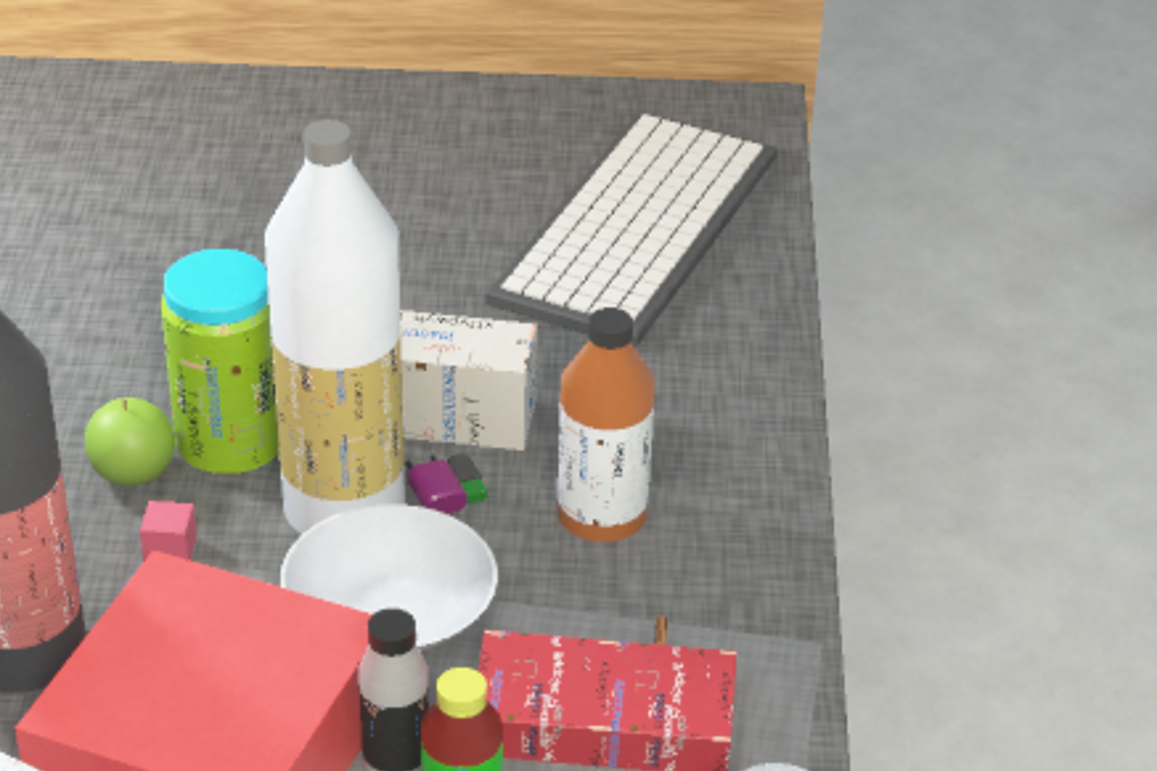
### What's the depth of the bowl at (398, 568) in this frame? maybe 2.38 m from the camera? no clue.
1.76 m.

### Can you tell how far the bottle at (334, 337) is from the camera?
1.67 m.

